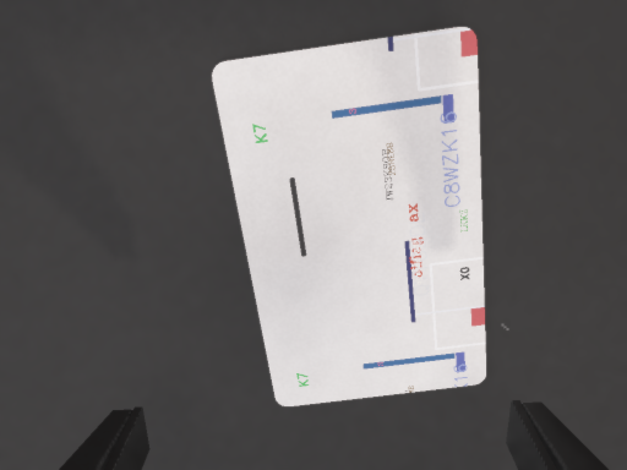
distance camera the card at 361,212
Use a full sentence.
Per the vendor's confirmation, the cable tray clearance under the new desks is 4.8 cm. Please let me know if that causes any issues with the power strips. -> Along the camera's viewing axis, the card at 361,212 is 12 cm out.
